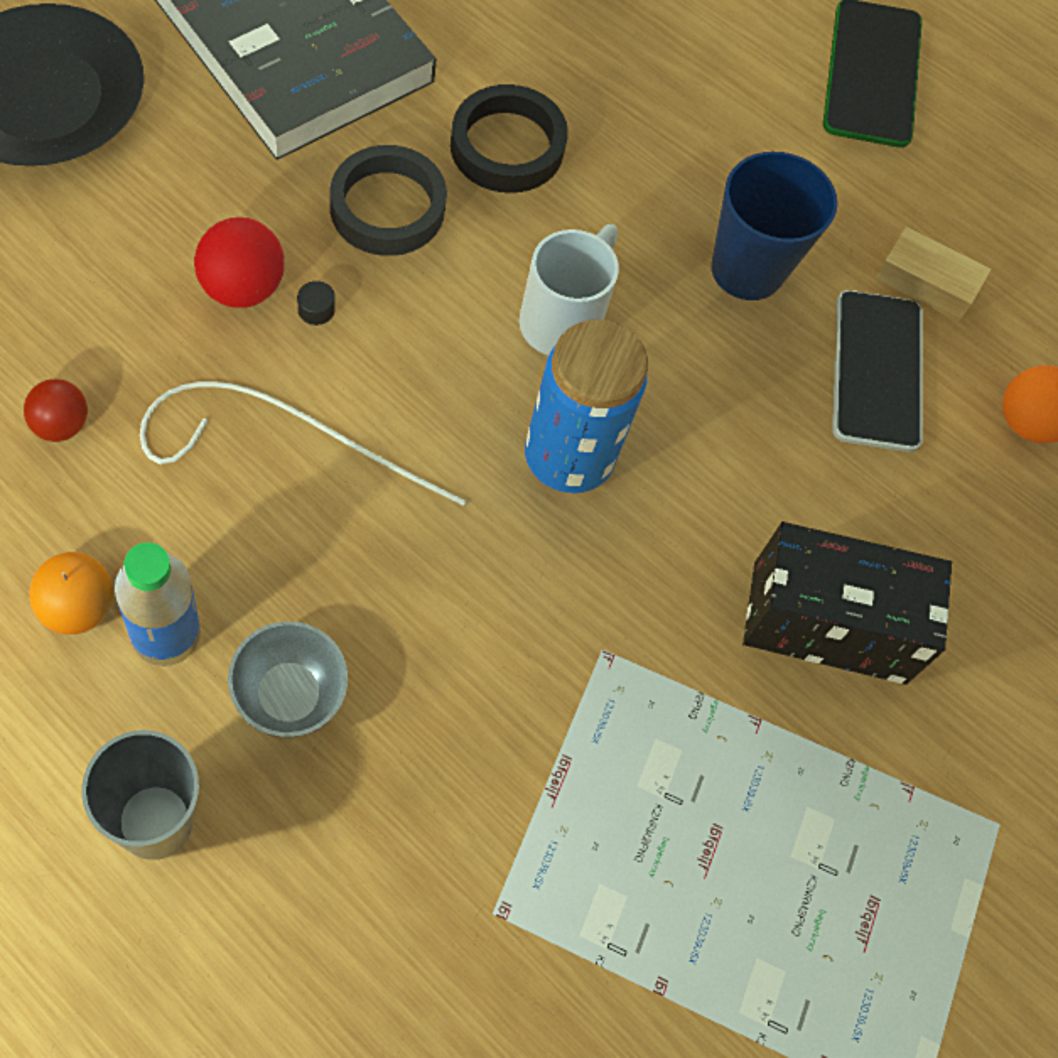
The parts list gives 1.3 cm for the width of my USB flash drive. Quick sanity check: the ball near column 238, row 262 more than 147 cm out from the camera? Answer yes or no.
no
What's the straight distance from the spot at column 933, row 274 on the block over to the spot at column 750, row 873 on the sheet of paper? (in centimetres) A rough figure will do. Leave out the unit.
52
